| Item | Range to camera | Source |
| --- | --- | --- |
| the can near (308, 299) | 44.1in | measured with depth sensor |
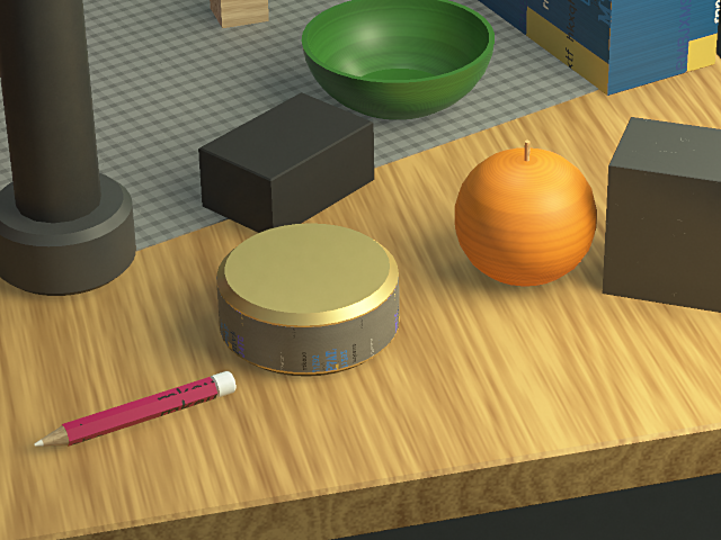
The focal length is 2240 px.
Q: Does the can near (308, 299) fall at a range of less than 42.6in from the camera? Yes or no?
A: No.
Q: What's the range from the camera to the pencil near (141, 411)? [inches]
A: 43.1in.
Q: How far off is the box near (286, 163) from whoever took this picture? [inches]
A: 48.4in.
